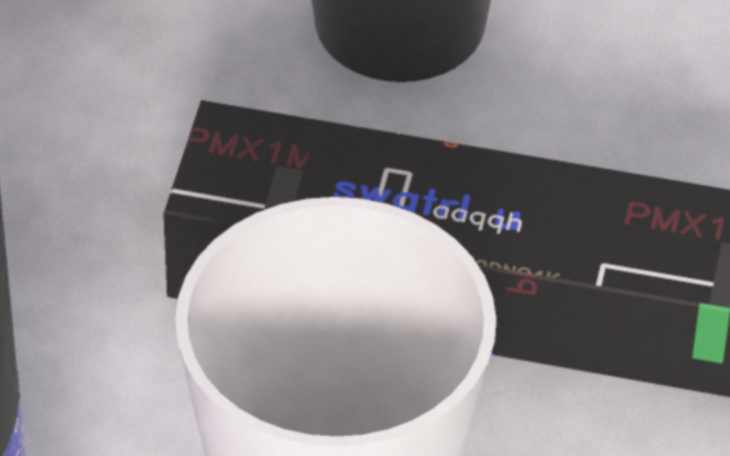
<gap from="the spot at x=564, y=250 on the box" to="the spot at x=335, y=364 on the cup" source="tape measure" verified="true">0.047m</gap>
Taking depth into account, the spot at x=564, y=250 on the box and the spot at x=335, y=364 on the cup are 0.047m apart.
